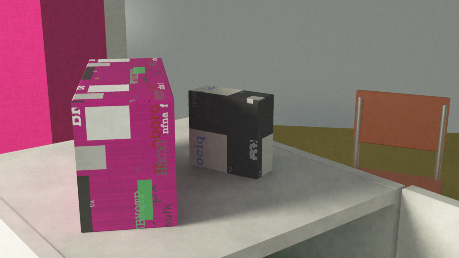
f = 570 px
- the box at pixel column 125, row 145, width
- 67 mm
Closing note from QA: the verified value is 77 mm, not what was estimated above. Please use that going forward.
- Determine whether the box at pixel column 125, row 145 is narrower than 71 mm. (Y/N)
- N
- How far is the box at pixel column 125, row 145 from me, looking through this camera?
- 446 mm
